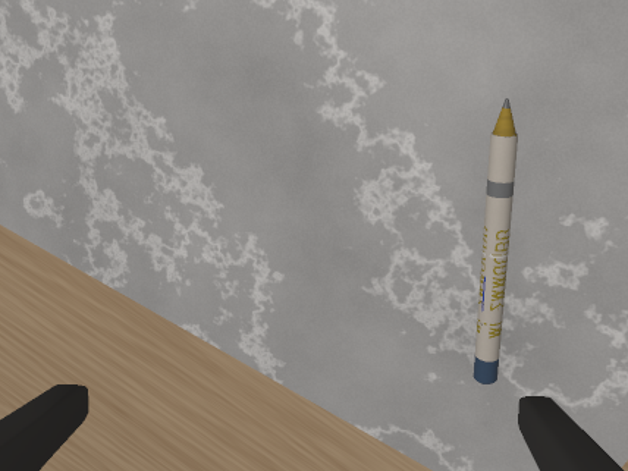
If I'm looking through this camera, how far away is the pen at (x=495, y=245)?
Around 0.2 metres
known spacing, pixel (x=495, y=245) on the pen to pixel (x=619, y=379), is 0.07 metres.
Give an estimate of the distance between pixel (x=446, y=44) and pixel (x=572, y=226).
Around 0.08 metres
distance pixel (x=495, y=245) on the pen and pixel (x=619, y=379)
0.07 metres
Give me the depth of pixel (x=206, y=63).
Around 0.23 metres
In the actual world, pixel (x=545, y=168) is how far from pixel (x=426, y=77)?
Around 0.05 metres
